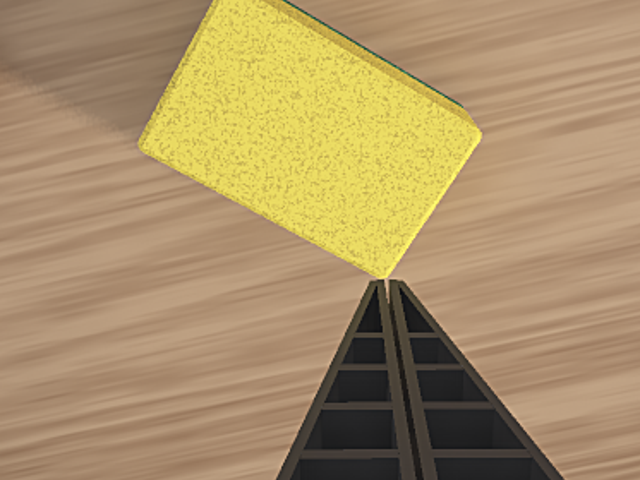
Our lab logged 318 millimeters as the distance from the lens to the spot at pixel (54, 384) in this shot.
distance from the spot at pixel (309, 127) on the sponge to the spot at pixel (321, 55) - 23 millimeters
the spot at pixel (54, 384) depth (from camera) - 318 millimeters
